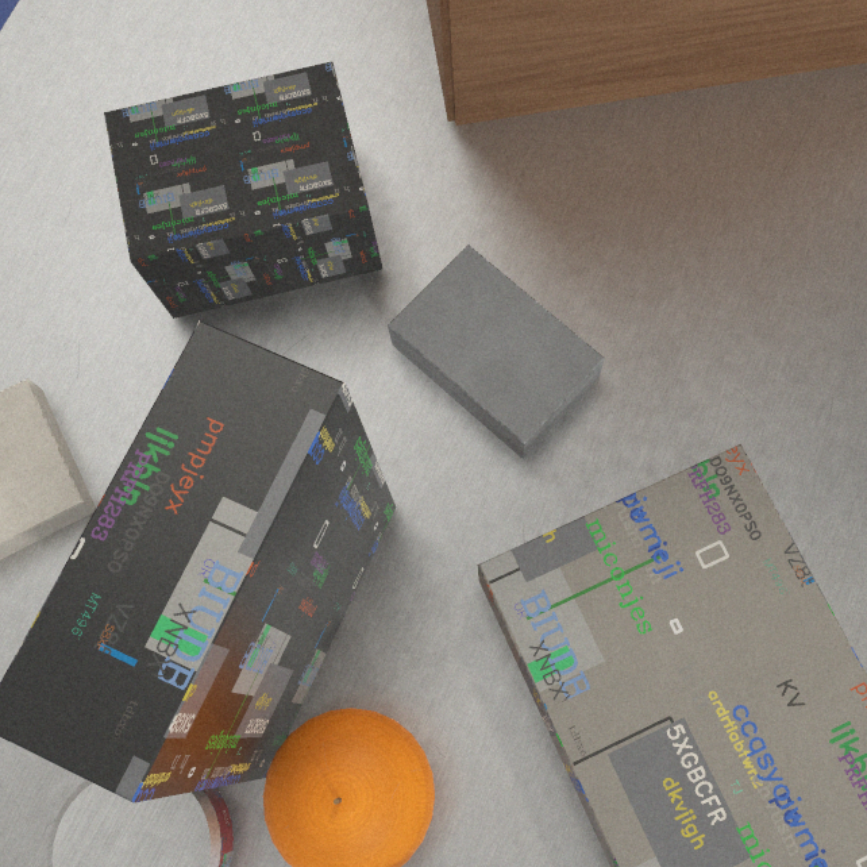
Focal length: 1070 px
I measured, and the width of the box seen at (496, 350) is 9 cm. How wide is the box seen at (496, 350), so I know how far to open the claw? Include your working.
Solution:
Physical size ≈ 9.0 cm, as given
So the width is 9.0 cm.
